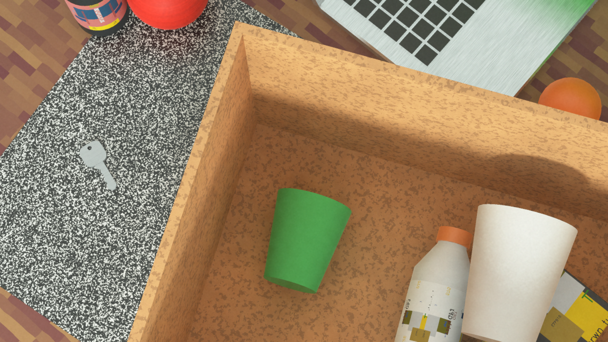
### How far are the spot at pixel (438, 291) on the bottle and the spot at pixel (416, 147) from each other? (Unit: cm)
12.5

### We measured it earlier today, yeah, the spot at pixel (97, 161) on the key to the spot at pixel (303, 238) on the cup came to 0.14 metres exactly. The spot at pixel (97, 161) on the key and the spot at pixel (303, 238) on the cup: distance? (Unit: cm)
14

